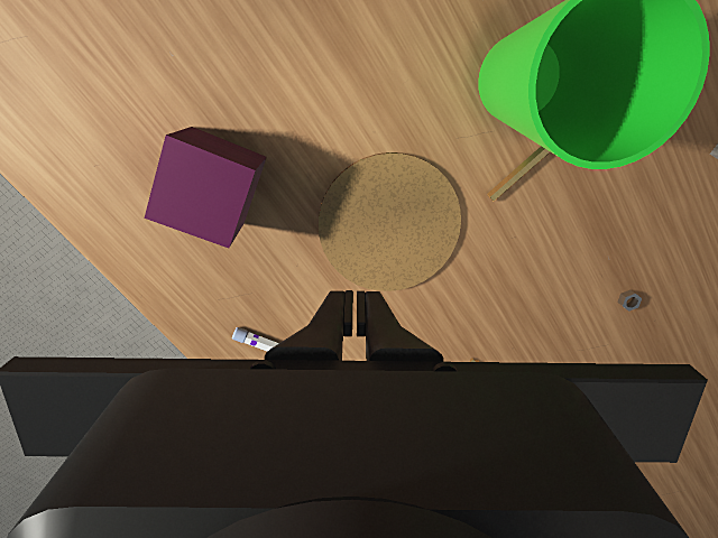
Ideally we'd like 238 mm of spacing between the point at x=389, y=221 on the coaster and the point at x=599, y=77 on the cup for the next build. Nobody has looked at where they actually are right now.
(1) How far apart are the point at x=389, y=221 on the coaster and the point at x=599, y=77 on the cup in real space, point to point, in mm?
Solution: 143 mm
